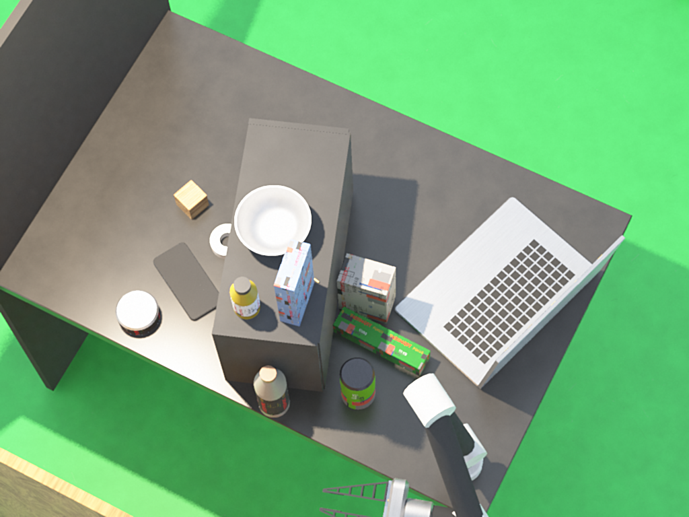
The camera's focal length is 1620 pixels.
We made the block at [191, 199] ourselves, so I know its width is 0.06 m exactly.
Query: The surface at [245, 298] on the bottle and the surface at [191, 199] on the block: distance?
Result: 0.5 m
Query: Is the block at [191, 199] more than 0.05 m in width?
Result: yes
